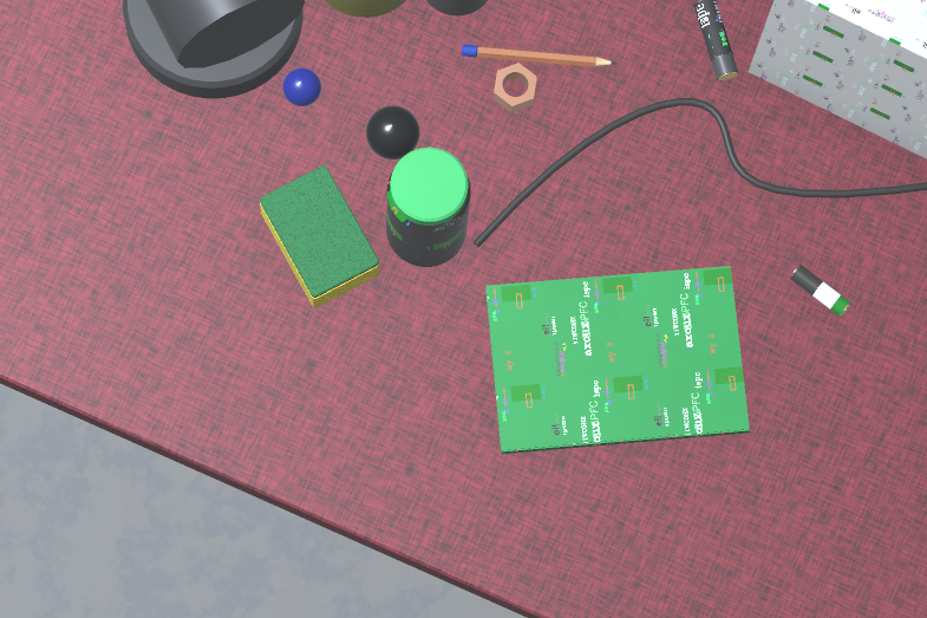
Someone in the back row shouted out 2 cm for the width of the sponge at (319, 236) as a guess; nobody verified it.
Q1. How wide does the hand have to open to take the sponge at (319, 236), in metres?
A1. 0.06 m

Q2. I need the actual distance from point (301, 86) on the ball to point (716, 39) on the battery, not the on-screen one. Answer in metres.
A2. 0.33 m

